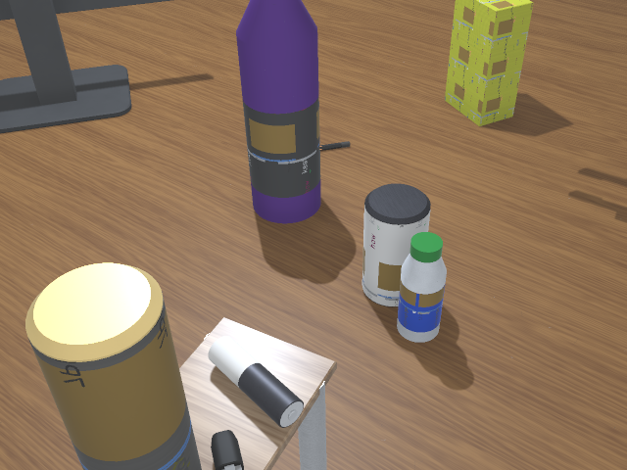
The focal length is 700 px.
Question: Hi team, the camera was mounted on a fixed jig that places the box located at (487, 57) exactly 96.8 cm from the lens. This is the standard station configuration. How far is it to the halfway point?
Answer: 48.4 cm

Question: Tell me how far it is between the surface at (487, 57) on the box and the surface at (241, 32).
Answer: 39.4 cm

